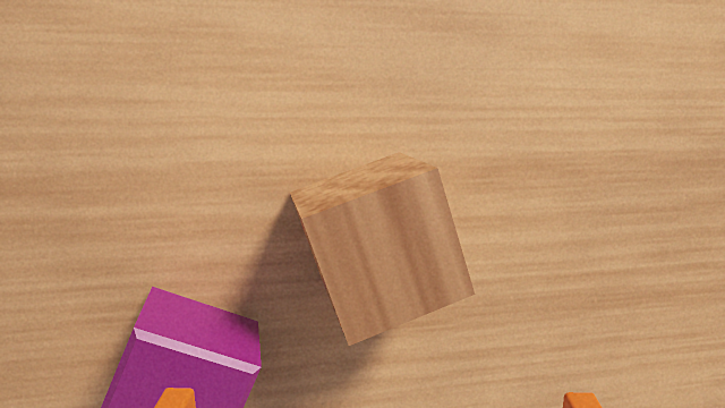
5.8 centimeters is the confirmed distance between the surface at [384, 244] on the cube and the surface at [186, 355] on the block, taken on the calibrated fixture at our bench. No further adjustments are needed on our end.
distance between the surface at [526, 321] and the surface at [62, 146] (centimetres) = 16.1
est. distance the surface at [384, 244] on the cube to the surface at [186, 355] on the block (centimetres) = 5.8
